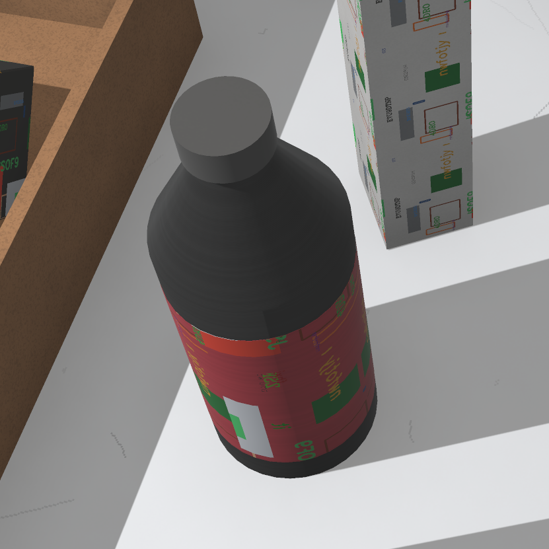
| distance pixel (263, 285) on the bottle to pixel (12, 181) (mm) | 215 |
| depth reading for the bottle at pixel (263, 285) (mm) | 409 |
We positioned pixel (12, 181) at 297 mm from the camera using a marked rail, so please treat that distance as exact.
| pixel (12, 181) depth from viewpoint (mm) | 297 |
